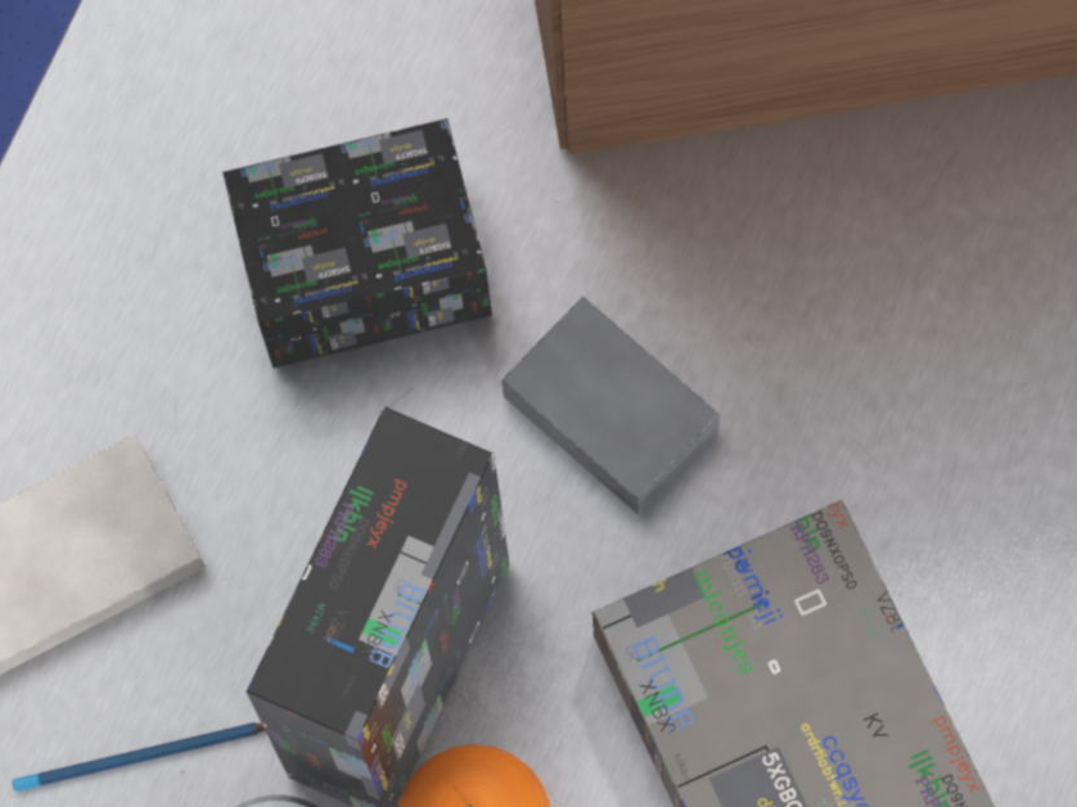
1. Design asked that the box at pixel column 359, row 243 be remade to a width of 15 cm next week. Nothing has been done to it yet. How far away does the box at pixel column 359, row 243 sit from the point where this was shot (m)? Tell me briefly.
Estimated at 1.94 m.
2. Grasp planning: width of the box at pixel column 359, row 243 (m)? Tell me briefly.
Looks like 0.13 m.
